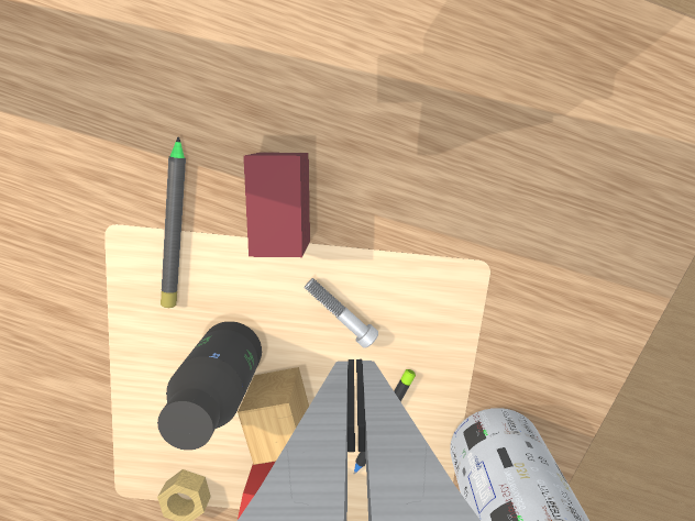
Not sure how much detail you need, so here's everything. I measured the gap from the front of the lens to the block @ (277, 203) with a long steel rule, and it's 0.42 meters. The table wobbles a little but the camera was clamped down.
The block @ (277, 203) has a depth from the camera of 0.42 meters.
